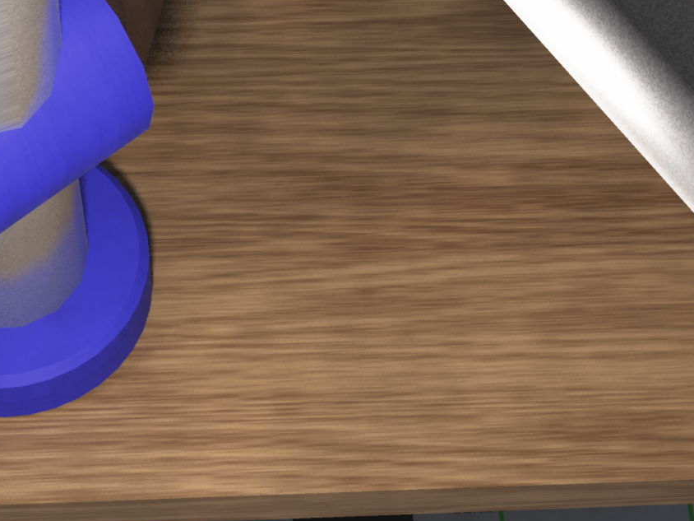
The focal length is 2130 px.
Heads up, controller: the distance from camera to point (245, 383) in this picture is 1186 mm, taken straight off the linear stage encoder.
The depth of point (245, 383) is 1186 mm.
